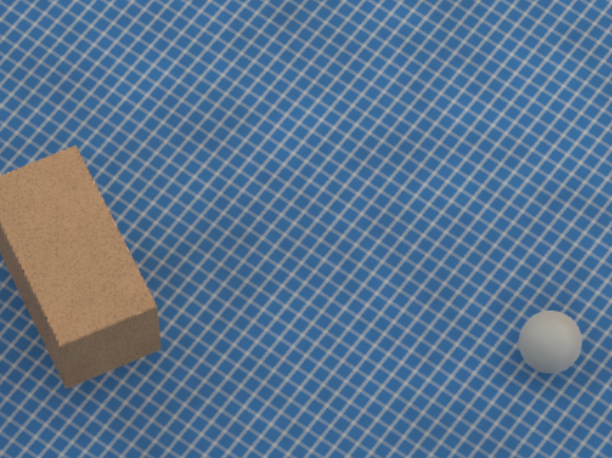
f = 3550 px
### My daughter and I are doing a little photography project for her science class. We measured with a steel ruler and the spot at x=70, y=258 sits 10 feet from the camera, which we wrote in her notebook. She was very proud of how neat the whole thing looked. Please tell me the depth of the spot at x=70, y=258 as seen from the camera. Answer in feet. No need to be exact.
10 feet.

